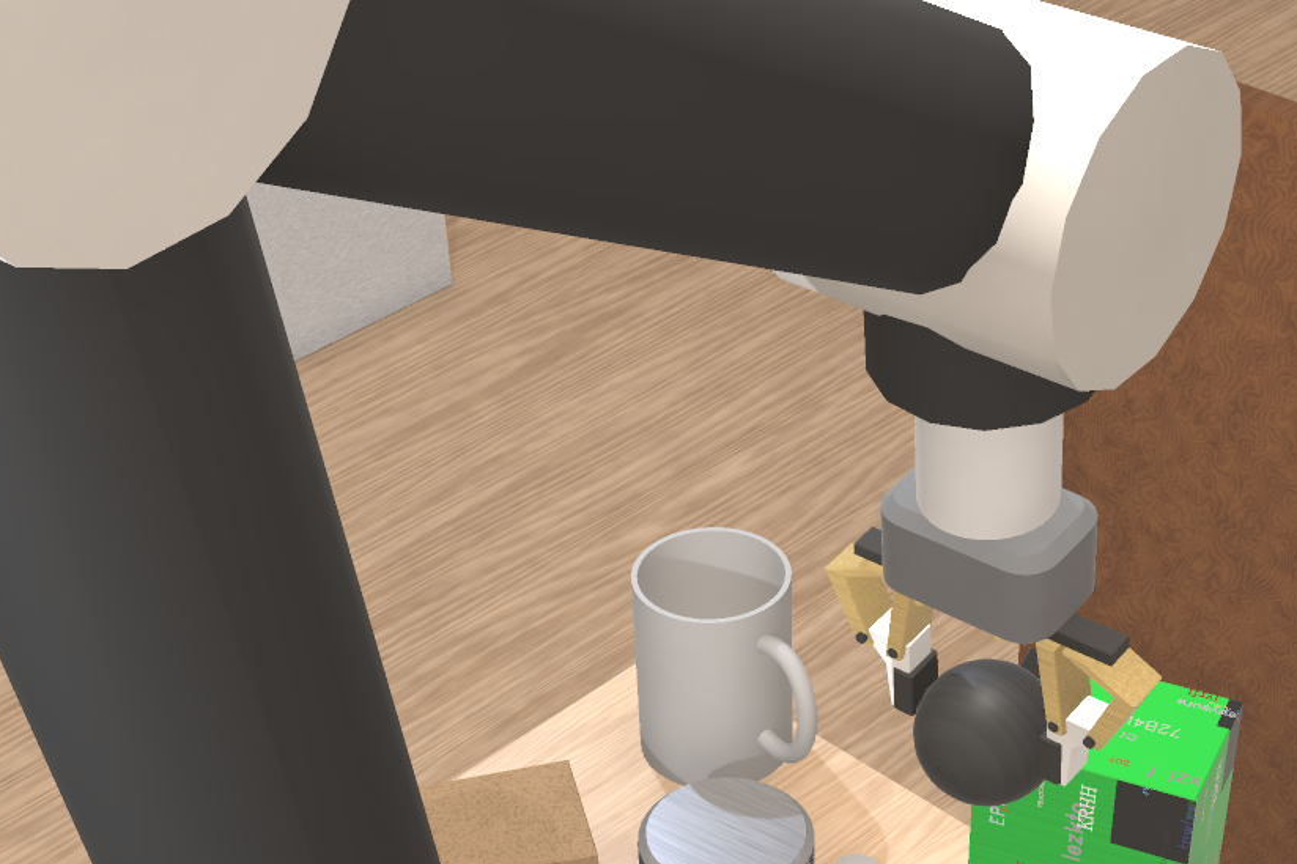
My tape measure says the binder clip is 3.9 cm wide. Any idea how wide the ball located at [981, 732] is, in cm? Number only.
4.9
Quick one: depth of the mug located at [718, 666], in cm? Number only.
116.3
